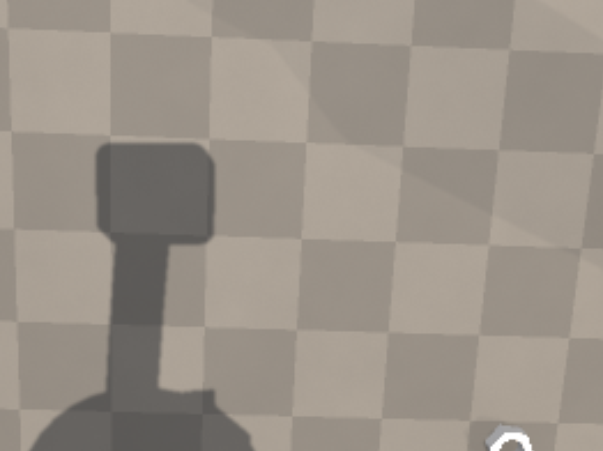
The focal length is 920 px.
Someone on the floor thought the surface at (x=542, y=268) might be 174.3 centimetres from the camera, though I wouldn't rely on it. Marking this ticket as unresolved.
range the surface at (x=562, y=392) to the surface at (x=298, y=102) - 13.1 centimetres
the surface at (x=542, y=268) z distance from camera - 30.2 centimetres
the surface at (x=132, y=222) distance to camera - 28.9 centimetres
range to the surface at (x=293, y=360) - 30.1 centimetres
